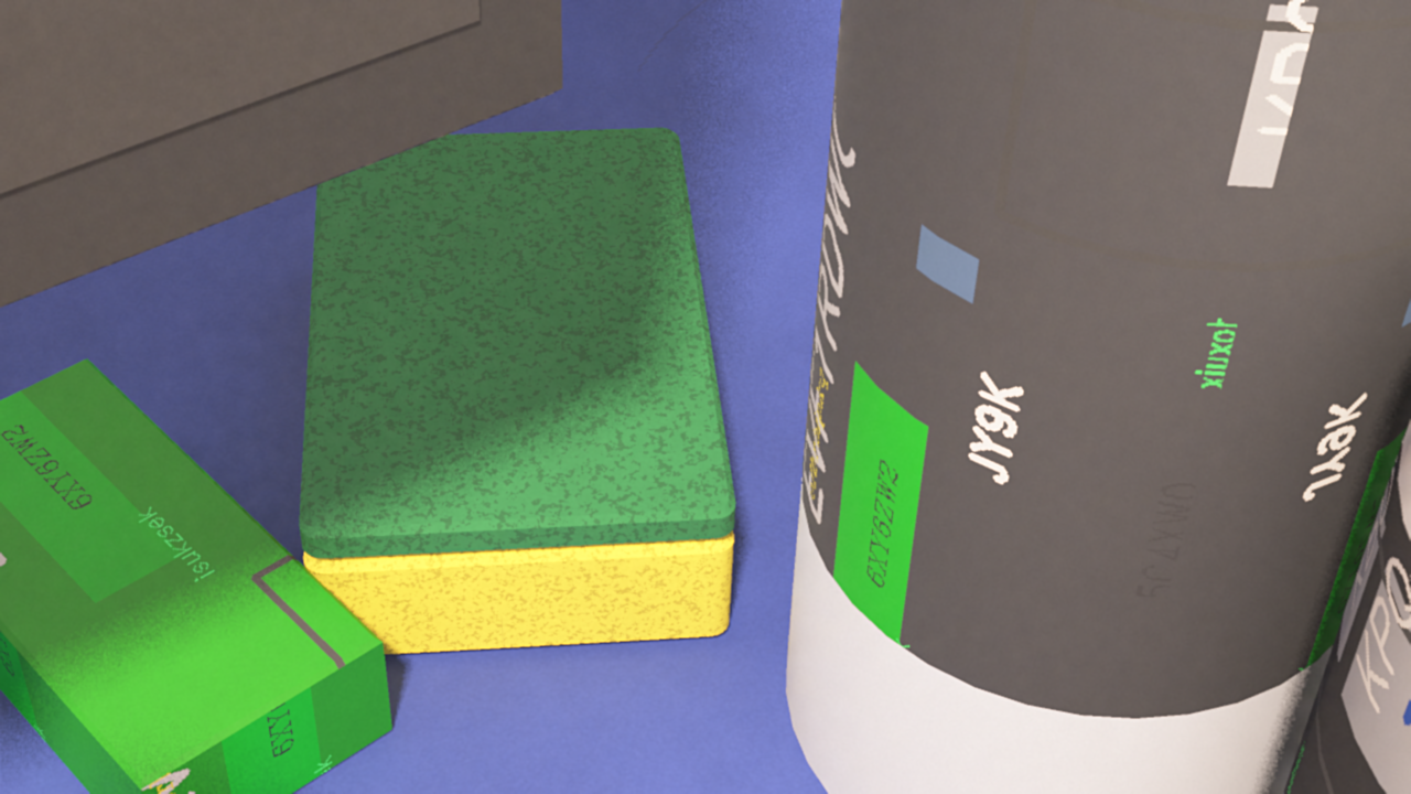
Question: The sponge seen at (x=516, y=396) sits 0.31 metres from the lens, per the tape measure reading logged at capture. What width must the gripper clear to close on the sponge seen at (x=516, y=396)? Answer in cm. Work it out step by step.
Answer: Distance from the camera = 31.0 cm (from the question)
Opposite edges: (305, 400), (716, 377)
Span in the image = sqrt((716 - 305)^2 + (400 - 377)^2) = 412 px
Focal length ≈ 2180 px
Actual span = distance from the camera * span in the image / focal length = 31.0 * 412 / 2180 = 5.9 cm
